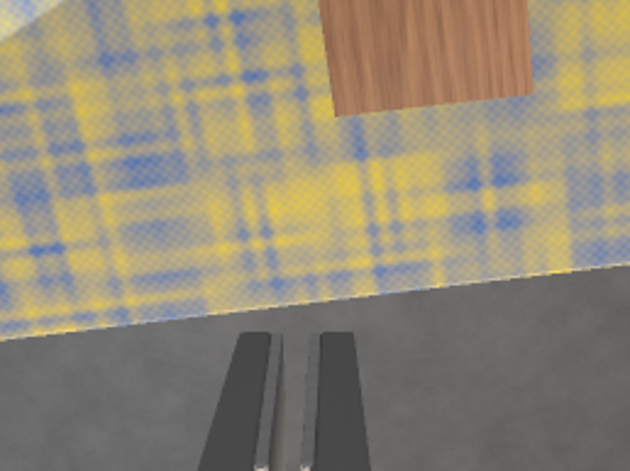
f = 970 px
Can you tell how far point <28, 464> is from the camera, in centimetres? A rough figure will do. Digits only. 145
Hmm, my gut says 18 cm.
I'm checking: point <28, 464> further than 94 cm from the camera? Yes
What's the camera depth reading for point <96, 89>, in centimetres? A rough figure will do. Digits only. 21
